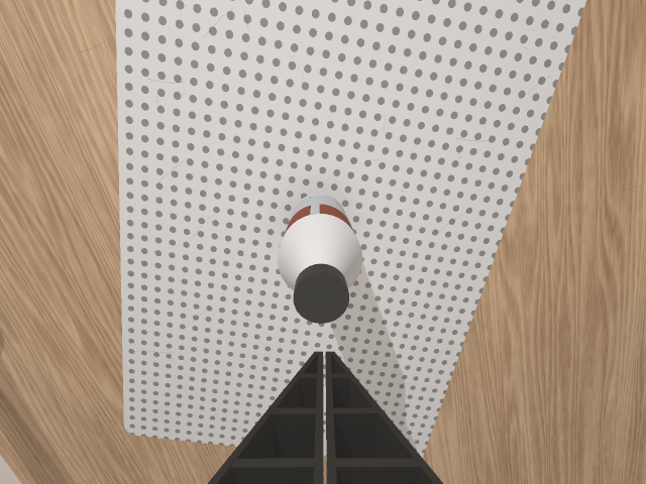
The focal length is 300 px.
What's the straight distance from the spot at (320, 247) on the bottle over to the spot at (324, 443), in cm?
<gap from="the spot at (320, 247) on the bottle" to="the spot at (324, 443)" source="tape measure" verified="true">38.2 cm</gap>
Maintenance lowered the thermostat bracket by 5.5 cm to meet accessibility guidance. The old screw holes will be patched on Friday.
38.2 cm
